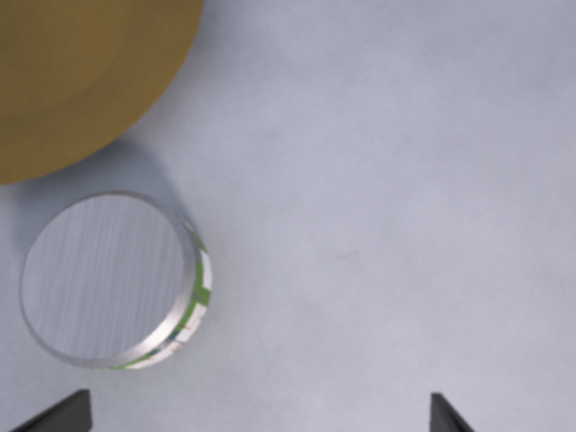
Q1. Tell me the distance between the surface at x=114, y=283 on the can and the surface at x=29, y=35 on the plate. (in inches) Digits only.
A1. 7.3

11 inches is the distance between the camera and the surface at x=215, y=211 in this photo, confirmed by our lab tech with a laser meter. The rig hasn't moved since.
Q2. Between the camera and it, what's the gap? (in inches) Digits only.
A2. 11

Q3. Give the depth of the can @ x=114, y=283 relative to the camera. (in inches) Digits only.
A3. 9.4

